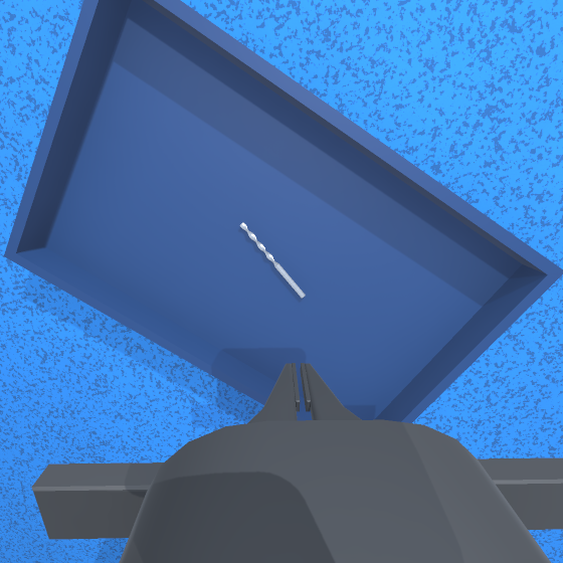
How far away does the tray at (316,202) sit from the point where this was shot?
roughly 7.1 inches
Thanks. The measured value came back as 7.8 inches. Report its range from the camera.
7.8 inches
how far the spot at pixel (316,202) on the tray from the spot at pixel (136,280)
roughly 5.4 inches
